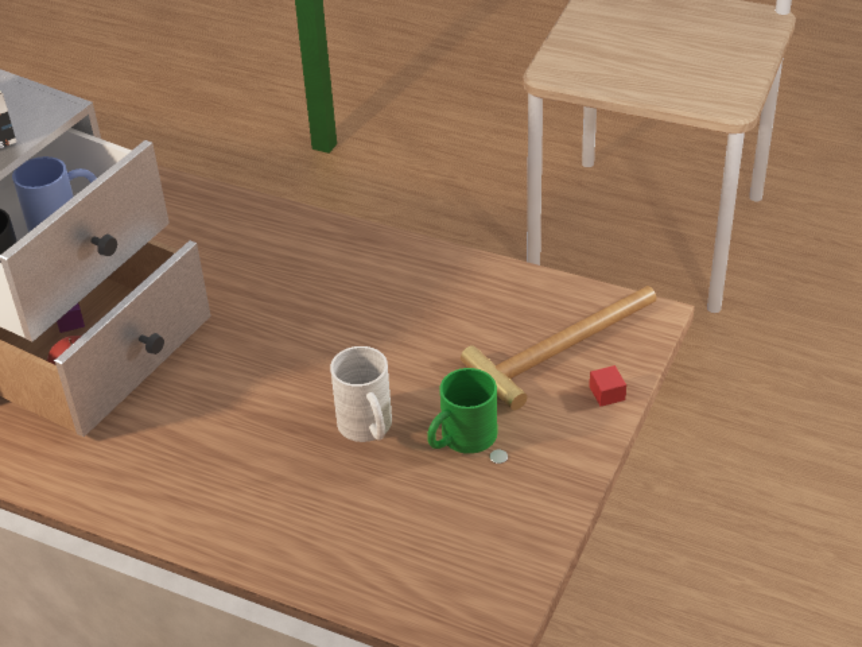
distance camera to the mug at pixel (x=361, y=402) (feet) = 5.8
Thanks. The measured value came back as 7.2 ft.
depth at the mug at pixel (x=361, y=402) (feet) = 7.2
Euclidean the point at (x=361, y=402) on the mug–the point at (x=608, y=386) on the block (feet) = 1.3
